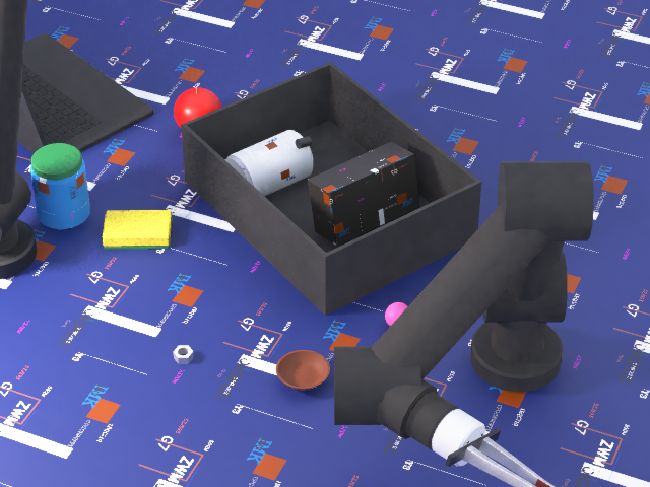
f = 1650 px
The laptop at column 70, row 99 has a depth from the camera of 9.6 feet.
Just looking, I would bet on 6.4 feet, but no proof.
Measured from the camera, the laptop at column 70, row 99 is 9.6 feet away.
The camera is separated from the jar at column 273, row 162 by 8.8 feet.
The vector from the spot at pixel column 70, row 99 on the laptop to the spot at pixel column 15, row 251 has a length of 1.4 feet.
